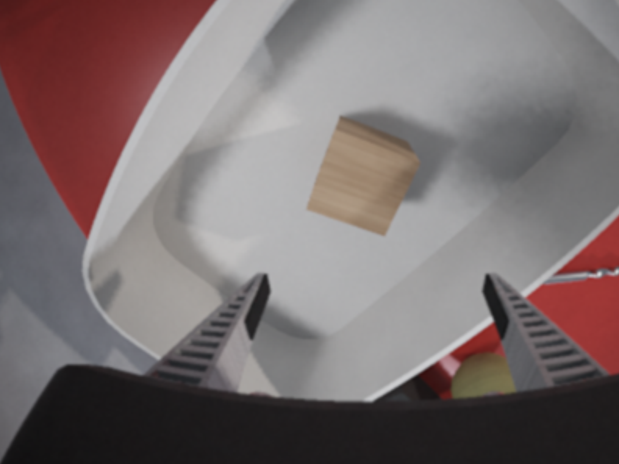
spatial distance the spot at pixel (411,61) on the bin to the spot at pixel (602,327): 34.1 centimeters
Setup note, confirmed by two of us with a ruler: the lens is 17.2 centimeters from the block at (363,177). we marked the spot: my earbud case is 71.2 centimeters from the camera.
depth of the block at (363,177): 17.2 centimeters
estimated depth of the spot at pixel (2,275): 36.6 centimeters
